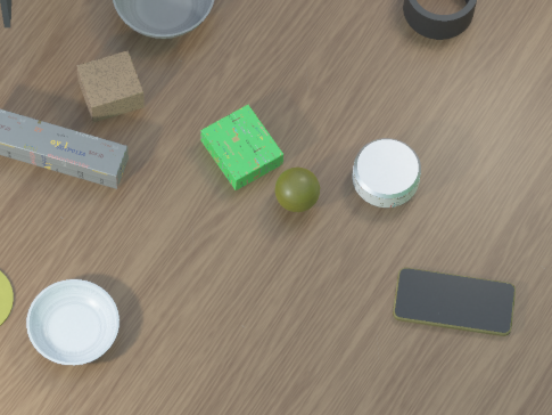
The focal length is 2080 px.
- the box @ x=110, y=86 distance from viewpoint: 2.66 m
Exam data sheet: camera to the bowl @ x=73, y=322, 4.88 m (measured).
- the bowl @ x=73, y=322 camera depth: 4.88 m
